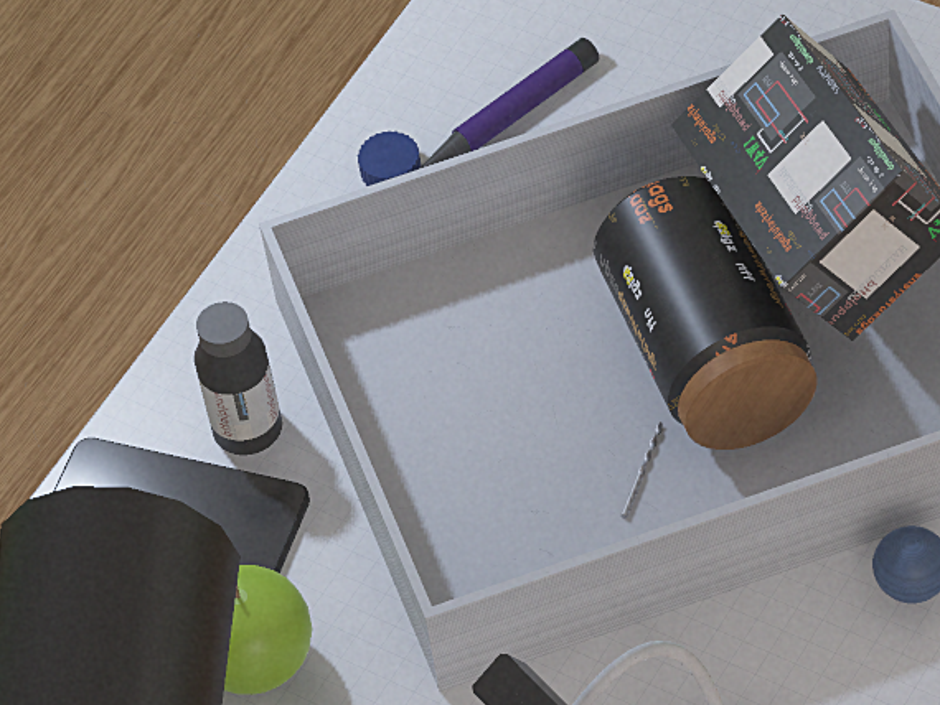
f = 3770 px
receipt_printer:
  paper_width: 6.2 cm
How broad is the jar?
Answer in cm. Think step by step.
Distance ≈ 213.4 cm
Edges: (638, 345), (773, 278)
Size in pixels = √((773 − 638)² + (345 − 278)²) = 151 px
Actual size = distance × size in pixels ÷ focal length = 213.4 × 151 ÷ 3770 = 8.5 cm
